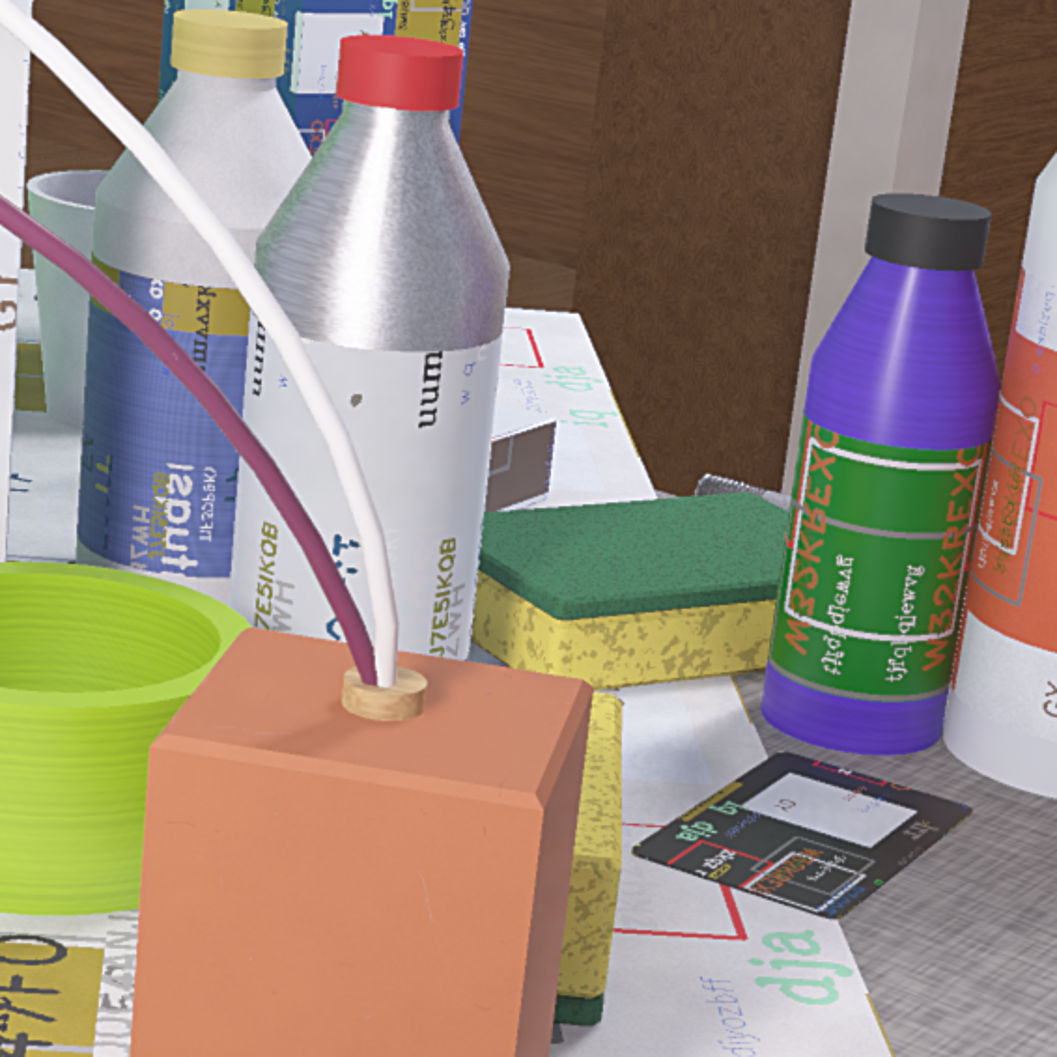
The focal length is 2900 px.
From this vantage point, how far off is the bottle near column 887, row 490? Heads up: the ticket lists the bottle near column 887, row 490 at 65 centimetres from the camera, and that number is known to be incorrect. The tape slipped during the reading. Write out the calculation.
True size: about 14.4 cm
Edges: (848, 752), (932, 196)
Size in pixels = sqrt((932 - 848)^2 + (752 - 196)^2) = 562 px
Depth = focal length * true size / size in pixels = 2900 * 14.4 / 562 = 74.3 cm
